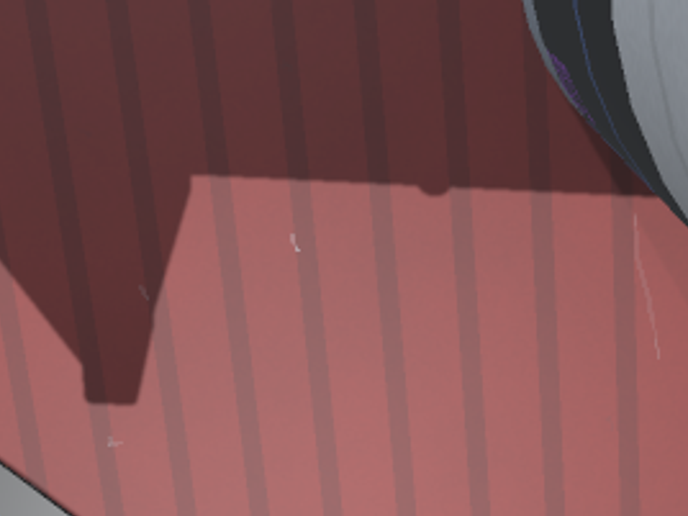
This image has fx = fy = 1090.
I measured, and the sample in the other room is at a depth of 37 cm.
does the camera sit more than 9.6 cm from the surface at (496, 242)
yes

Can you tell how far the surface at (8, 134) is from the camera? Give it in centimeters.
Estimated at 14.9 cm.

